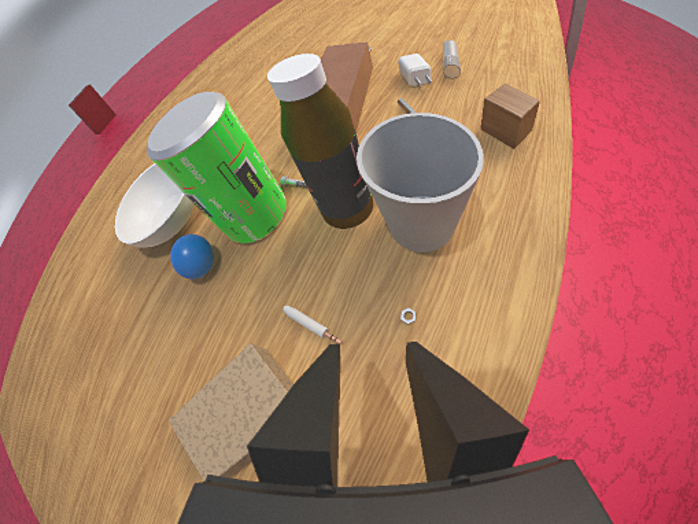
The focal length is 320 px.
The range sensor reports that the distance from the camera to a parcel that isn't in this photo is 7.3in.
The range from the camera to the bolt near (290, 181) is 11.1in.
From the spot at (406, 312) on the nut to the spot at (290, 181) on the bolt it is 6.3in.
